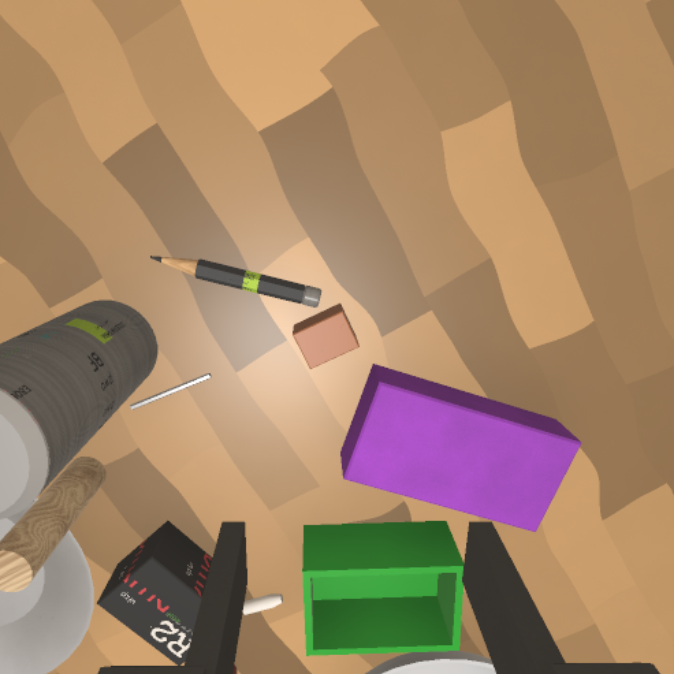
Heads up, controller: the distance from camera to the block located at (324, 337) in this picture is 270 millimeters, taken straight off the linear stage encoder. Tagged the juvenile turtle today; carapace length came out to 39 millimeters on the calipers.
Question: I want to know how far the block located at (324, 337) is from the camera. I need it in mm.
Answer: According to the information above, 270 millimeters.

